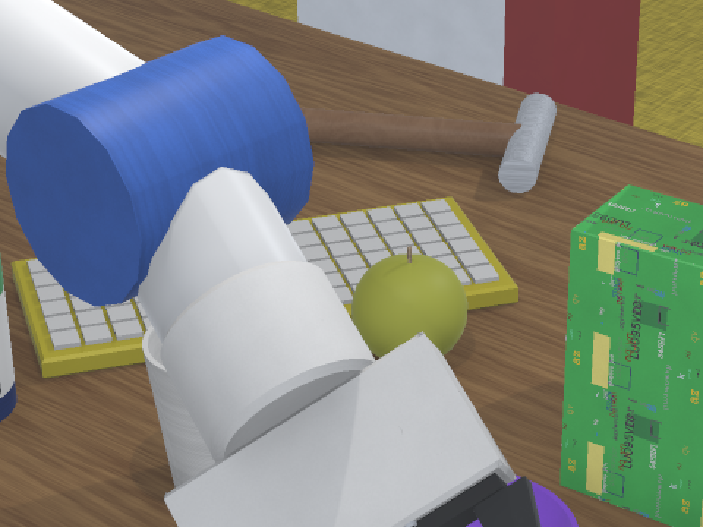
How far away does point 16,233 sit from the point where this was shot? Its depth is about 140.2 centimetres.
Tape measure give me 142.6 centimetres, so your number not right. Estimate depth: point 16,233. The camera is 142.6 centimetres from point 16,233.
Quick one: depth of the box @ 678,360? The camera is 107 centimetres from the box @ 678,360.
